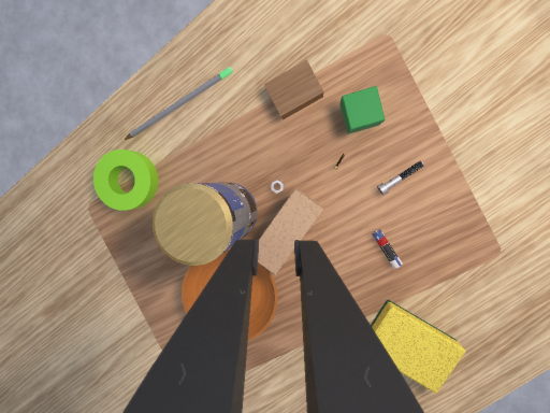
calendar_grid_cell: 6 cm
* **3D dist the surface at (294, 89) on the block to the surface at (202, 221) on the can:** 17 cm
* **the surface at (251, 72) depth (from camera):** 37 cm
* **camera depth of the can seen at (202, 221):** 26 cm
